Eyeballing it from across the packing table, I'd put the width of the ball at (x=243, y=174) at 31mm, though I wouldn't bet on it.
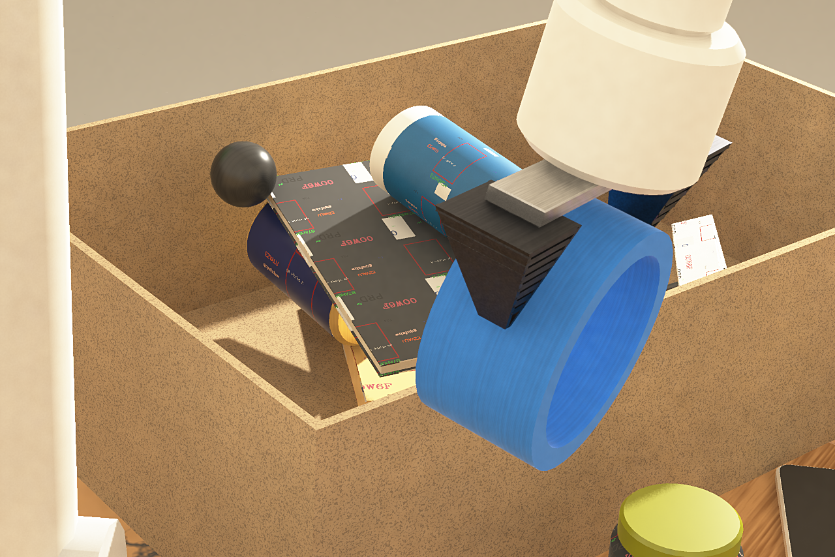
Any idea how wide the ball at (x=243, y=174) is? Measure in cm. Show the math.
Distance ~ 115.8 cm
Endpoints: (210, 174), (276, 174)
Size in pixels = 276 - 210 = 66 px
Focal length ~ 1670 px
True size = distance * size in pixels / focal length = 115.8 * 66 / 1670 = 4.6 cm
